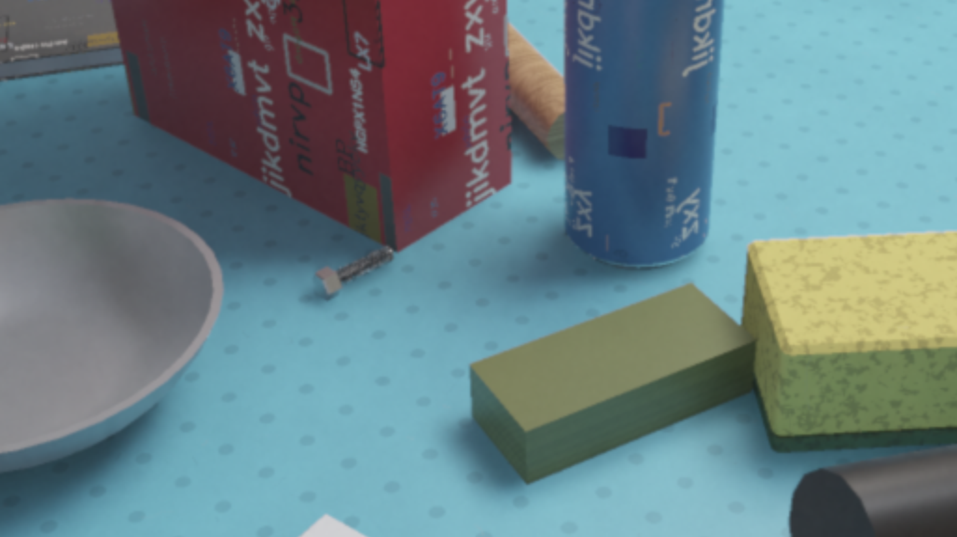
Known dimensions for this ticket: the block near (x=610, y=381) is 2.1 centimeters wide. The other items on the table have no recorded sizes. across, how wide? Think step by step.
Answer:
Actual span ≈ 2.1 cm (your figure)
No estimate is needed, so the answer is 2.1 cm.
